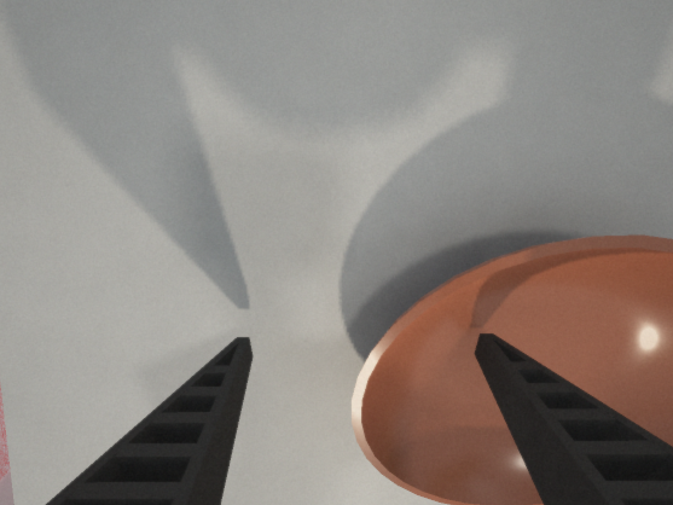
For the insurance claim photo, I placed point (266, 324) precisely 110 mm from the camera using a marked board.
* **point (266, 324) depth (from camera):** 110 mm
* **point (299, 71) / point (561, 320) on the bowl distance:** 111 mm
